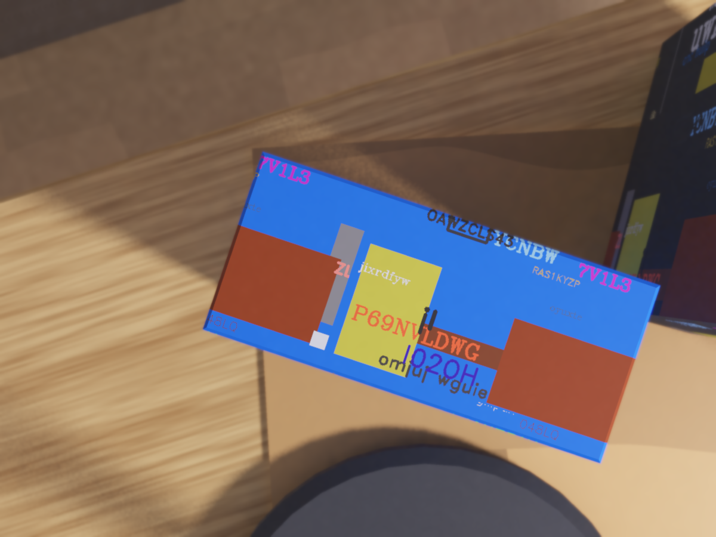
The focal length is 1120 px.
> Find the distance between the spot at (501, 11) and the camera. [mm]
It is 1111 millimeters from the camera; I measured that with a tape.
1111
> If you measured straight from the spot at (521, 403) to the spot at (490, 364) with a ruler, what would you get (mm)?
9
